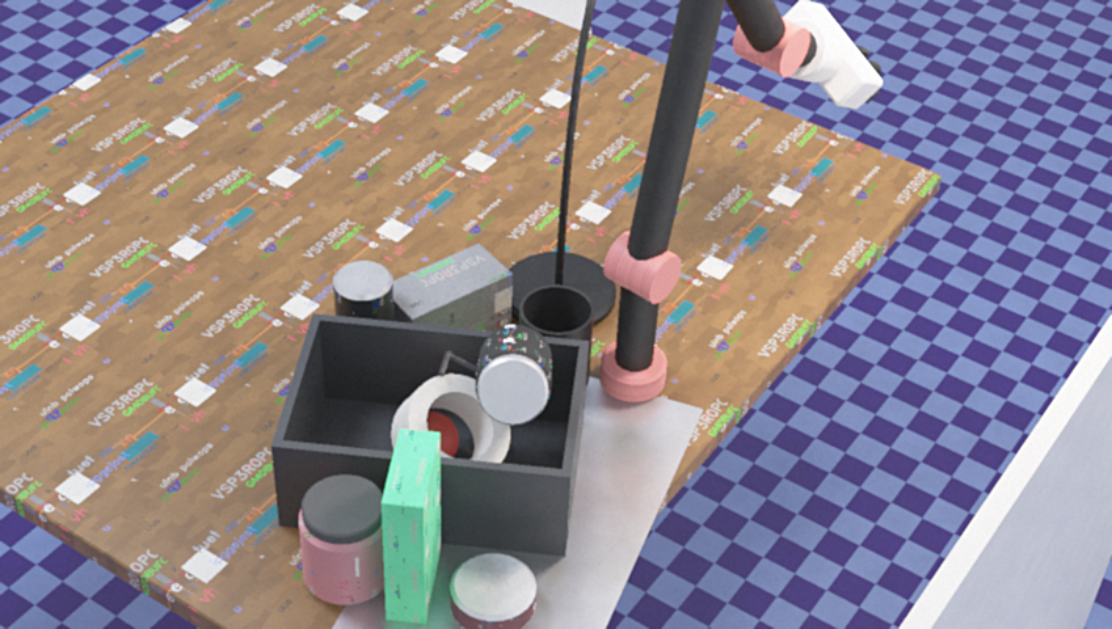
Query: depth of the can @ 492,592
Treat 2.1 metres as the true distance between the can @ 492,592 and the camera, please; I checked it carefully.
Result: 2.1 metres.
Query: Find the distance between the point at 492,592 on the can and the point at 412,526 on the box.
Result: Roughly 0.16 metres.
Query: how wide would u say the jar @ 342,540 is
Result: Roughly 0.1 metres.
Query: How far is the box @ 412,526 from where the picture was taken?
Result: Roughly 2 metres.
